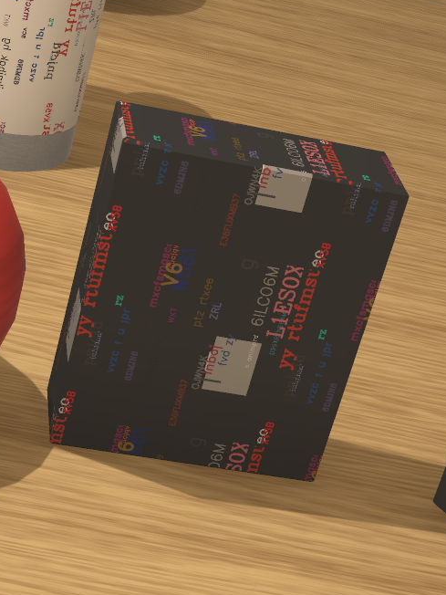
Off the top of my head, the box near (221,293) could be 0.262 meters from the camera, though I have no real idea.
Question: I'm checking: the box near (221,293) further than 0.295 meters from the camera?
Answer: Yep.

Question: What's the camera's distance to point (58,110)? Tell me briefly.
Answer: Maybe 0.585 meters.

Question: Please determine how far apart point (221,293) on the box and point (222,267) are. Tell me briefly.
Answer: Around 0.008 meters, point to point.

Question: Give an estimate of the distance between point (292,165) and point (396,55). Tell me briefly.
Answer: roughly 0.468 meters

